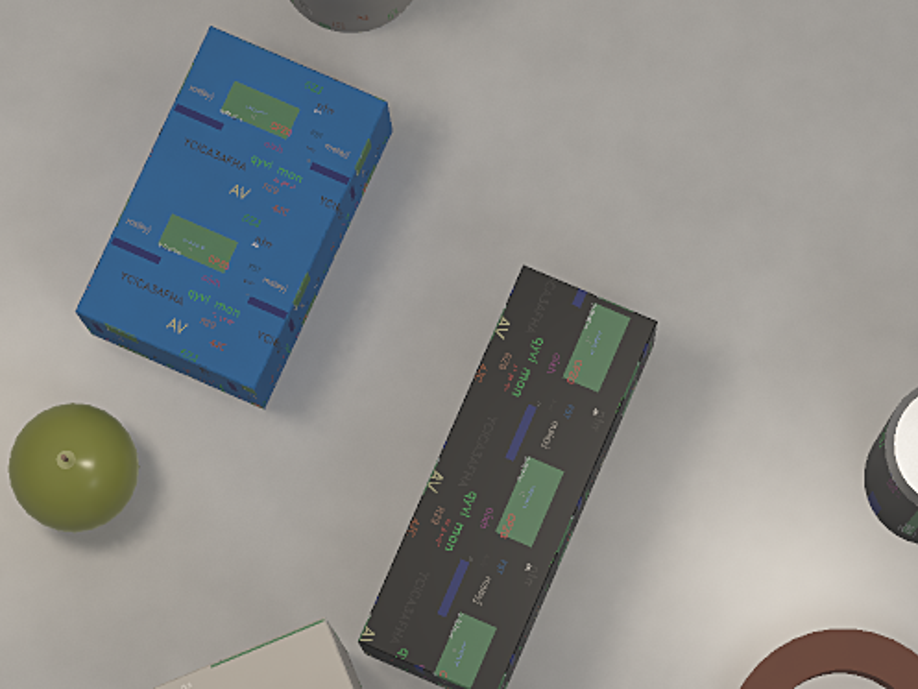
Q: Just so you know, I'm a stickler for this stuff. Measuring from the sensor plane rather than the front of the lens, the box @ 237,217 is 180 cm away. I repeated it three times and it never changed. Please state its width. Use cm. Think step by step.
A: Depth ~ 180.0 cm (from the question)
Opposite edges: (141, 172), (330, 259)
Apparent size = sqrt((330 - 141)**2 + (259 - 172)**2) = 208 px
Focal length ~ 3600 px
Physical size = depth * apparent size / focal length = 180.0 * 208 / 3600 = 10.4 cm
